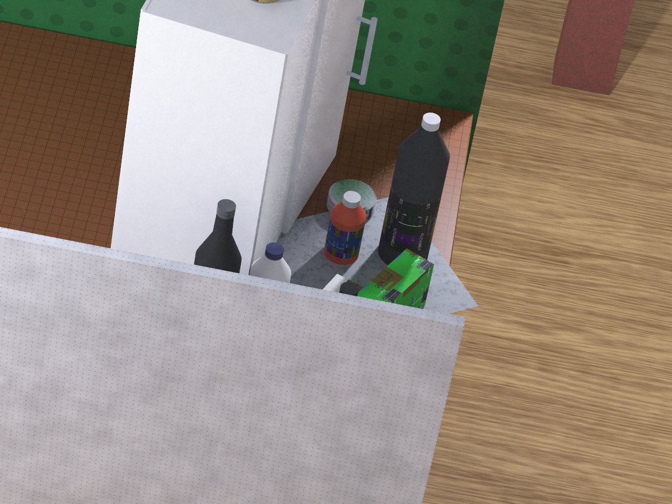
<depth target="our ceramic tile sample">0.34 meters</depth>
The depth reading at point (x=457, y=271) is 6.3 meters.
